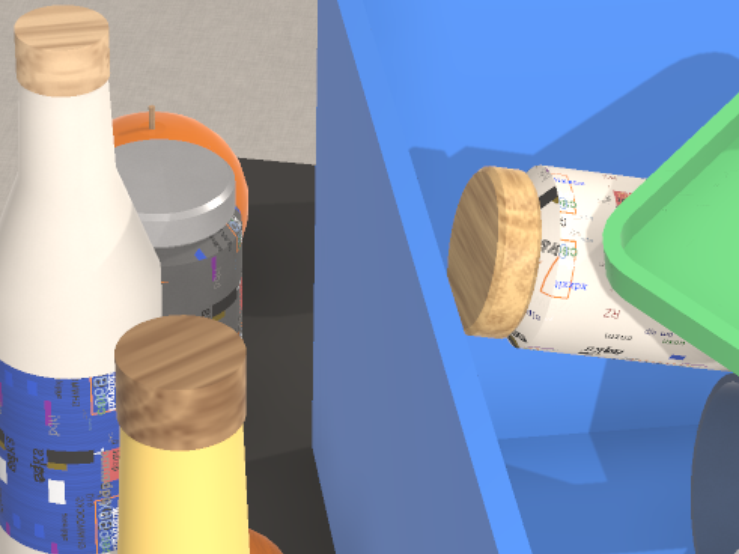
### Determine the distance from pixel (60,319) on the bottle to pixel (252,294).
~268mm

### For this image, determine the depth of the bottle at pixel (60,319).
~982mm

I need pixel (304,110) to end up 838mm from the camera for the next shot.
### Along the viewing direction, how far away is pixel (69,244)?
~976mm

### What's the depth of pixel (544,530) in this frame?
~1113mm

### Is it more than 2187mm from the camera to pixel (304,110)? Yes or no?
yes

